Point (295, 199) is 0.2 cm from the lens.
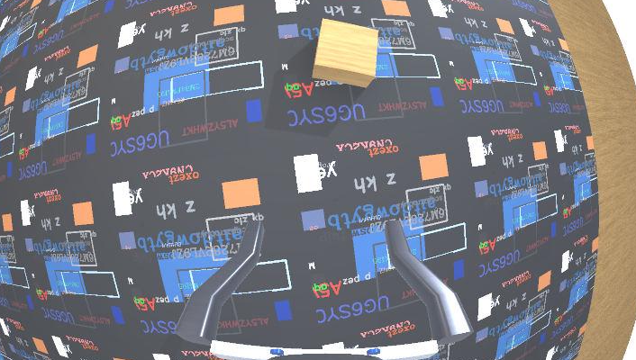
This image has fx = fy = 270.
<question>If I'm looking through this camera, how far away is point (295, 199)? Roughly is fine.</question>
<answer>That 0.2 cm doesn't fit this picture. I'd estimate 0.2 m.</answer>
